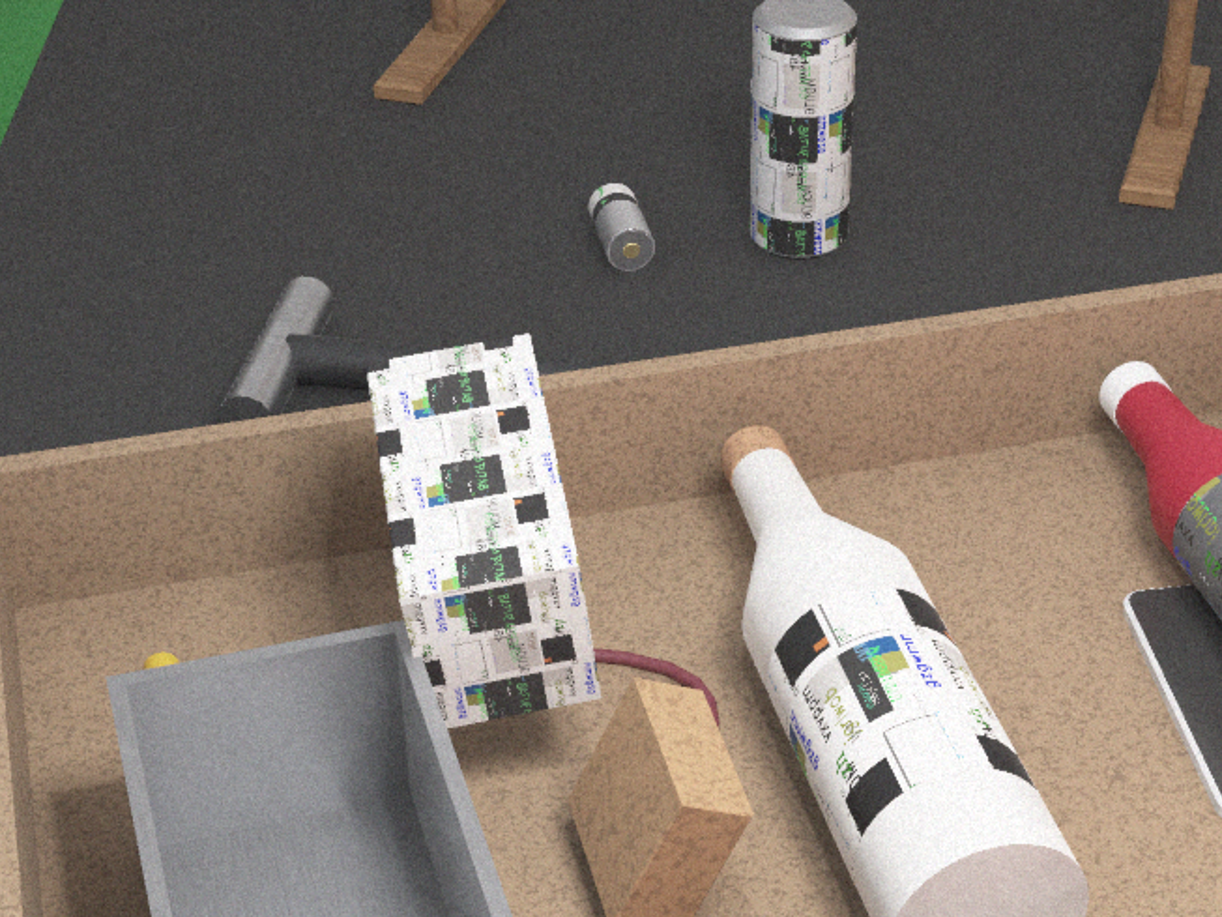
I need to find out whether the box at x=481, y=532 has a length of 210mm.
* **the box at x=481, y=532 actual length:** 150mm
